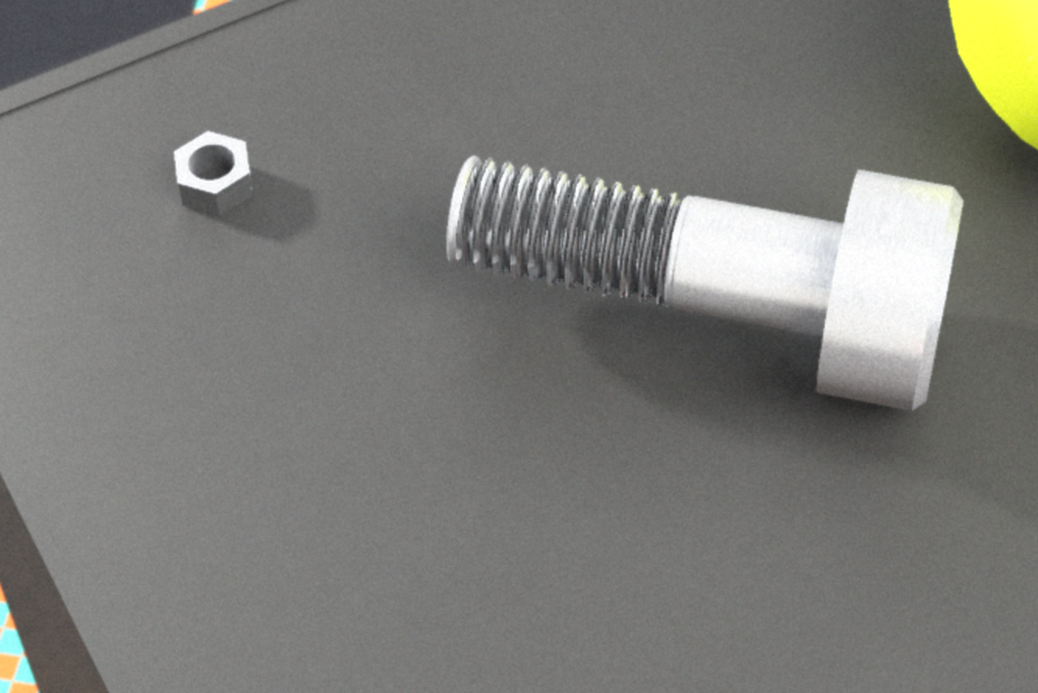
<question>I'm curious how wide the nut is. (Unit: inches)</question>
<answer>Approximately 0.5 inches.</answer>
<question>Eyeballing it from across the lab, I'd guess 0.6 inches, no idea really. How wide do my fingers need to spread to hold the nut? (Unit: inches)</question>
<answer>Approximately 0.5 inches.</answer>
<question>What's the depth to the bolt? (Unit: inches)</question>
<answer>Approximately 16.1 inches.</answer>
